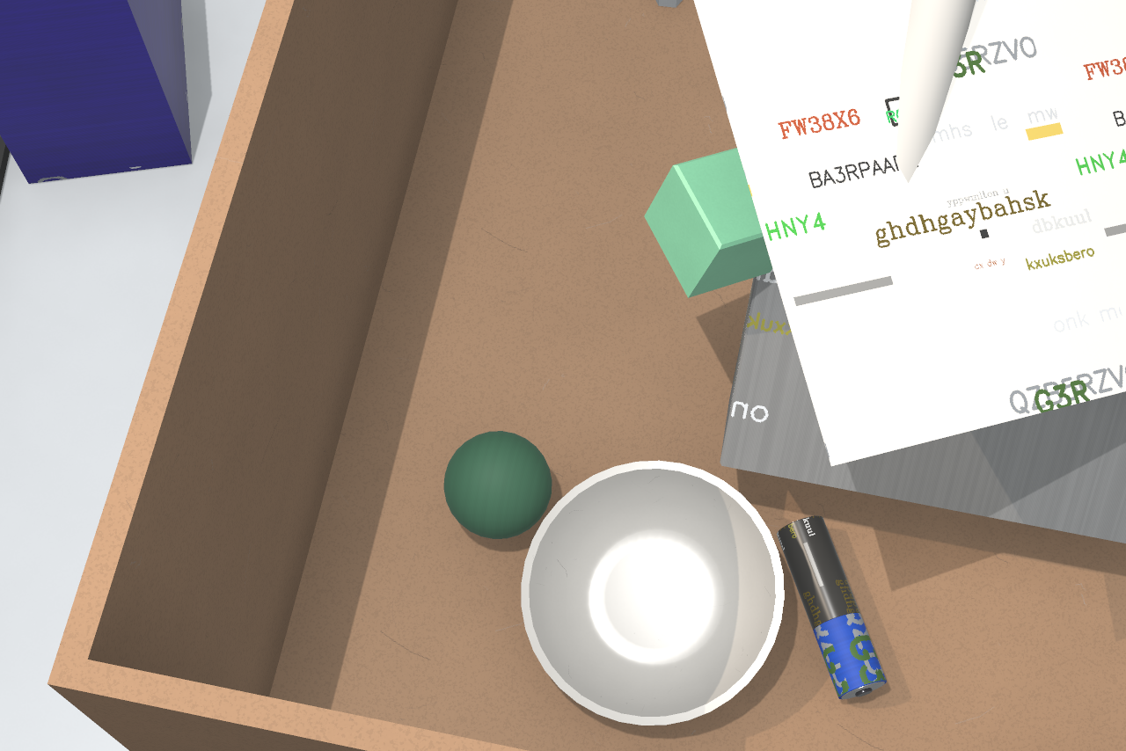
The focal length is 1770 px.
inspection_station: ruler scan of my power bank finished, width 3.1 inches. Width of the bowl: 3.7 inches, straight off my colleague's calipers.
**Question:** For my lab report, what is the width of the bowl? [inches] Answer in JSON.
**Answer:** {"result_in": 3.7}

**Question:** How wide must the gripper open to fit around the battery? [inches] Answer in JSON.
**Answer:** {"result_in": 0.7}

